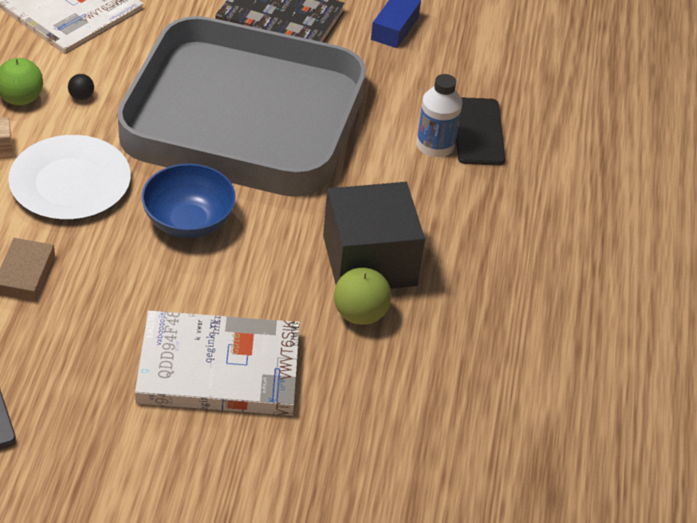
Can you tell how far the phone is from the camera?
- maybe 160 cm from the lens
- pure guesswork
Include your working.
True span ≈ 6.5 cm
Opposite edges: (458, 131), (502, 131)
Apparent span = 502 - 458 = 44 px
Focal length ≈ 1490 px
Depth = focal length × true span / apparent span = 1490 × 6.5 / 44 = 220.1 cm
